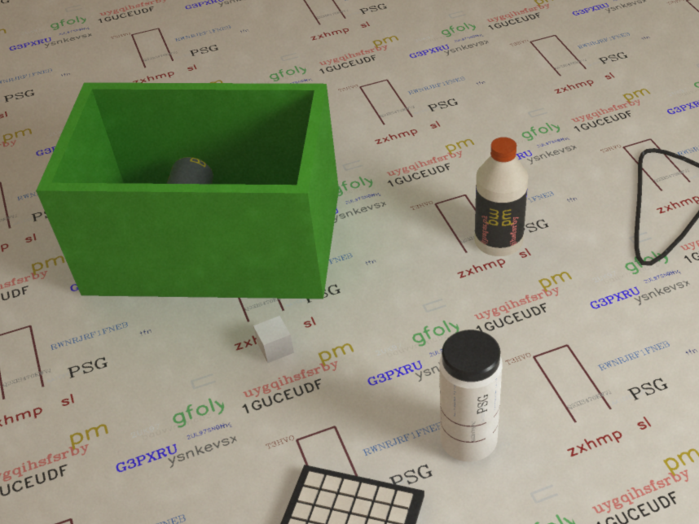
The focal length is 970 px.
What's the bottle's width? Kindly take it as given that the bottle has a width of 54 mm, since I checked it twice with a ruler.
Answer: 54 mm.
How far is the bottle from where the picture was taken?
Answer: 1028 mm.
